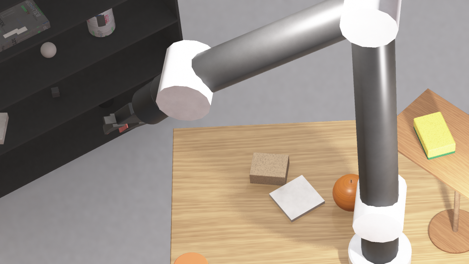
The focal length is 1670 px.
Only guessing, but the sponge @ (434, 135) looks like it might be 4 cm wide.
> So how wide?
Roughly 6 cm
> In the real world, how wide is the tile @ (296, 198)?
Roughly 9 cm
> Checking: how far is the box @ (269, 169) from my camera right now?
Roughly 360 cm
